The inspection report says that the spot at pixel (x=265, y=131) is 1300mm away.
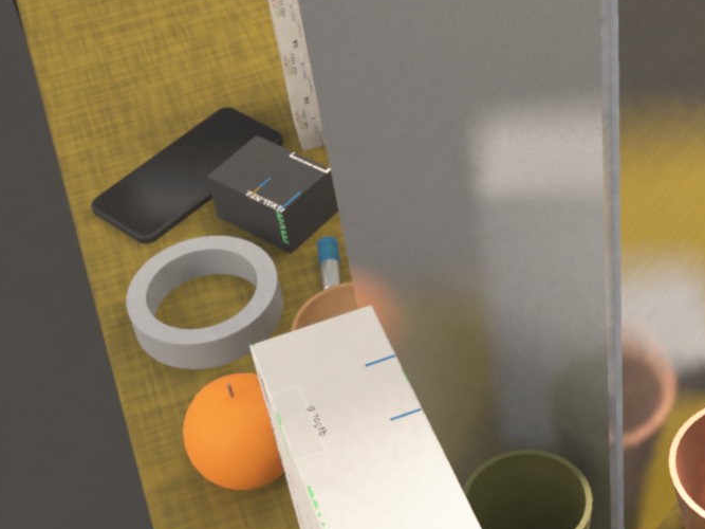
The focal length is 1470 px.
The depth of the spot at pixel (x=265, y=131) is 1300mm.
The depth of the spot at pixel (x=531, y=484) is 883mm.
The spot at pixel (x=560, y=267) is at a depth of 765mm.
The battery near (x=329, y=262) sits 1157mm from the camera.
